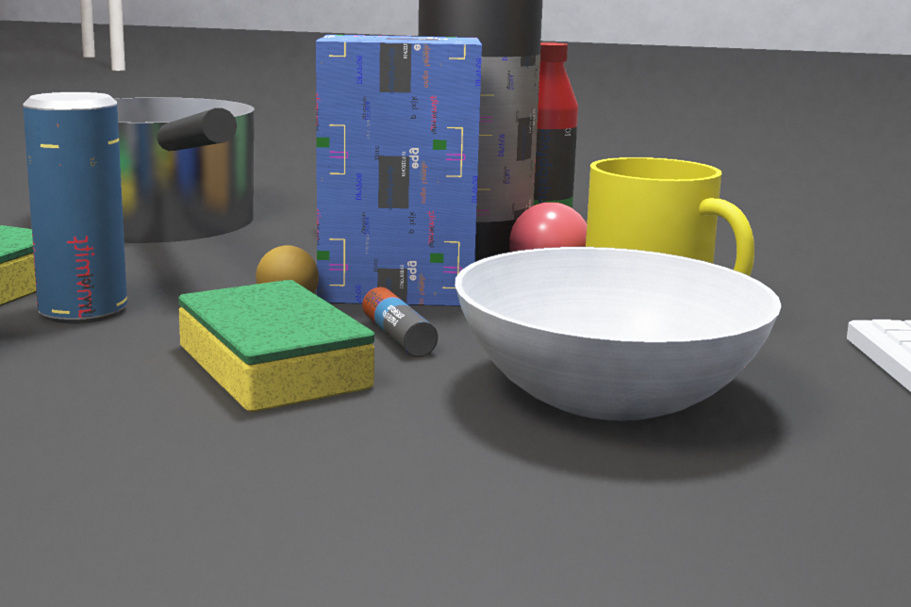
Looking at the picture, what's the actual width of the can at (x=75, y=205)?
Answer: 0.052 m
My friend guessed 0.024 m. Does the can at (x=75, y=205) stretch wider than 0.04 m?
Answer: yep
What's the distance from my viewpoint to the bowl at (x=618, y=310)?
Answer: 0.588 m
